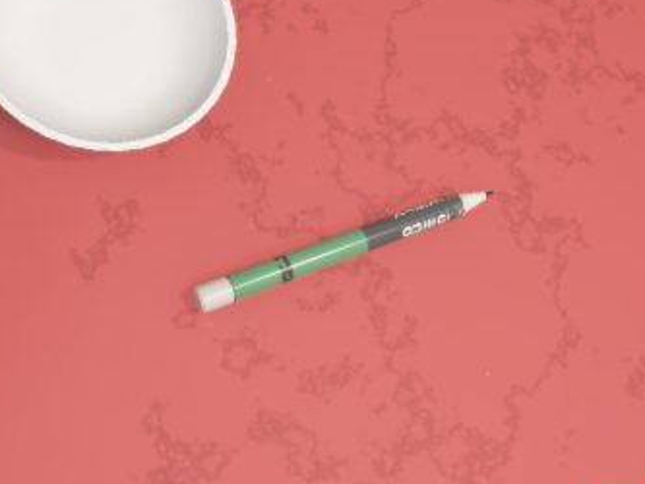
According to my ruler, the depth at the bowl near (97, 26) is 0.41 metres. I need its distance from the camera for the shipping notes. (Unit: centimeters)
41 cm.
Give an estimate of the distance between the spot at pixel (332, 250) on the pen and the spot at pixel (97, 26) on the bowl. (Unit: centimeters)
13.3 cm.
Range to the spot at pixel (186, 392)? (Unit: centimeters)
38.6 cm.
